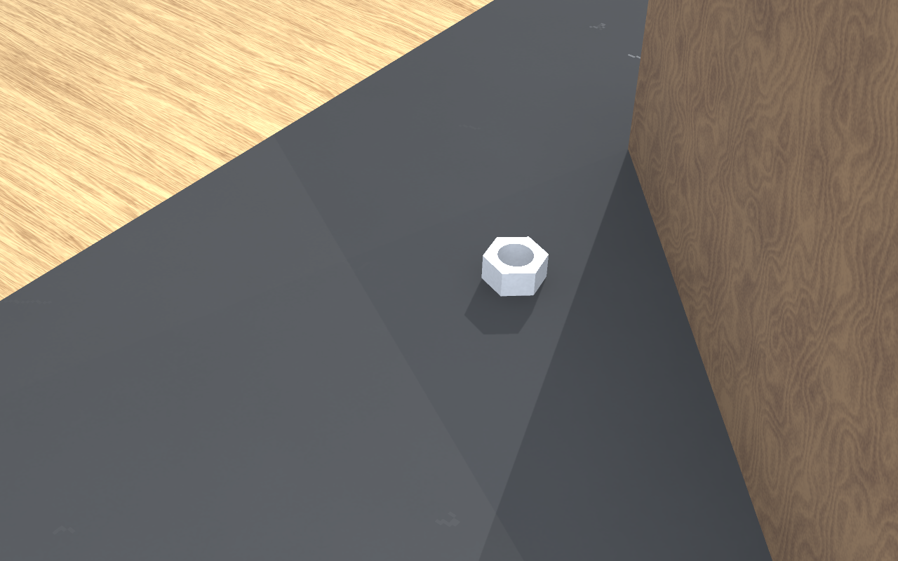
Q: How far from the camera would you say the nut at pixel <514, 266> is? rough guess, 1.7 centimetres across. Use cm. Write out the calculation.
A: True size ~ 1.4 cm
Opposite edges: (482, 266), (546, 266)
Size in the image = 546 - 482 = 64 px
Focal length ~ 1350 px
Distance from the camera = focal length * true size / size in the image = 1350 * 1.4 / 64 = 29.5 cm
